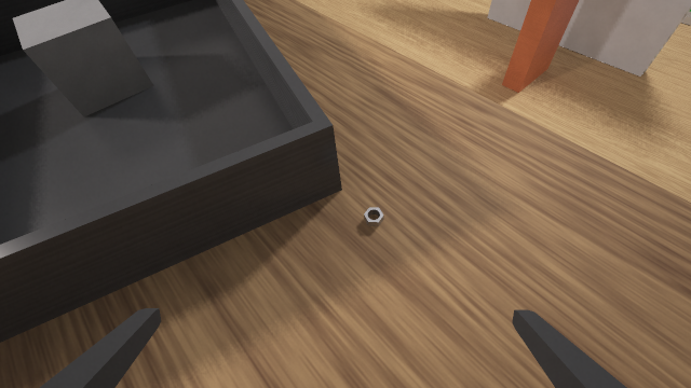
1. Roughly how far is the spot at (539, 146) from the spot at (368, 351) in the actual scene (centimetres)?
16.4 centimetres.
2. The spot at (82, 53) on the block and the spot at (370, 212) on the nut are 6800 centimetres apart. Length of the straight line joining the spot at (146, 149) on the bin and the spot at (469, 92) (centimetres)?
23.5 centimetres.
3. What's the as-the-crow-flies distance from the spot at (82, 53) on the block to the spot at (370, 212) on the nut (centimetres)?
Roughly 23.1 centimetres. The 6800 centimetres figure must have the wrong number or unit.
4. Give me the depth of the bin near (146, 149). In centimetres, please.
24 centimetres.
